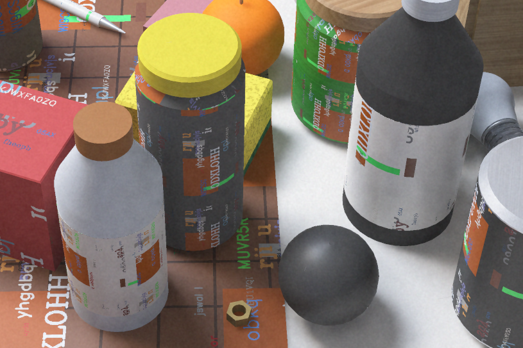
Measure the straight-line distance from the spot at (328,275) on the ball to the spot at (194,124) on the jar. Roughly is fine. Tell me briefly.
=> They're about 11 cm apart.
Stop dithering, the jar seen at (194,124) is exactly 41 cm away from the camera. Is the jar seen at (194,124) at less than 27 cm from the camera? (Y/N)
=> N.
